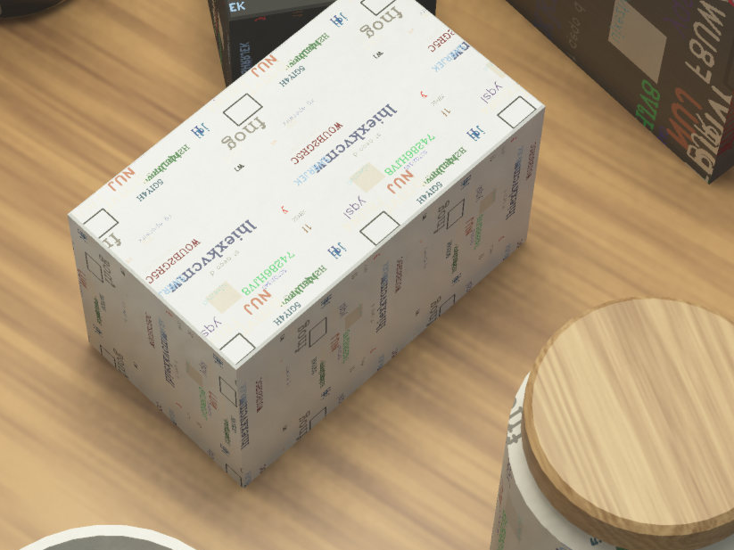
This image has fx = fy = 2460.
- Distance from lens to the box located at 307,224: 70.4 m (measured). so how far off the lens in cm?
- About 70.4 centimetres, going by the photo. Is 70.4 m a typo?
